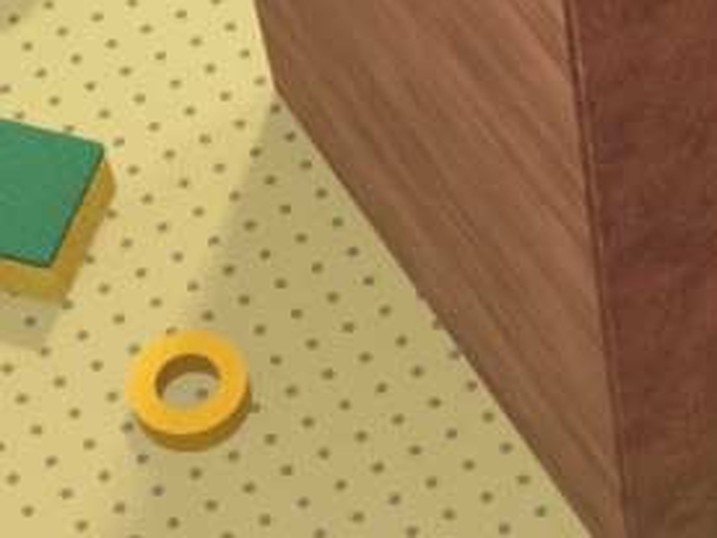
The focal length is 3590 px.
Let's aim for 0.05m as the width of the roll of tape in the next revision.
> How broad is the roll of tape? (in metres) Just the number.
0.06
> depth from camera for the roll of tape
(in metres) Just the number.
1.74
